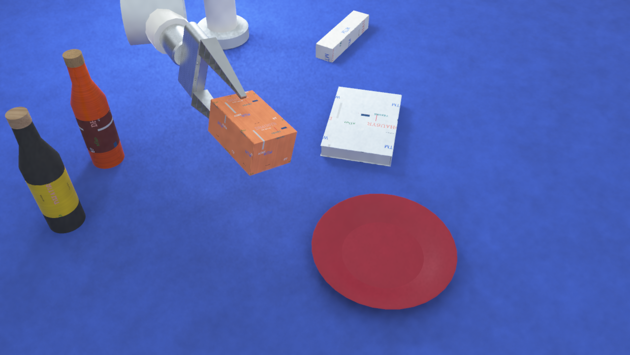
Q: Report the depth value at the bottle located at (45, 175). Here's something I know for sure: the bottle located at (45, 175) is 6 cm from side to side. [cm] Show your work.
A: Actual size ≈ 6.0 cm (from the question)
Edge pixels: (24, 178), (61, 160)
Size in the image = √((61 − 24)² + (178 − 160)²) = 41 px
Focal length ≈ 530 px
Distance from the camera = focal length × actual size / size in the image = 530 × 6.0 / 41 = 77.6 cm
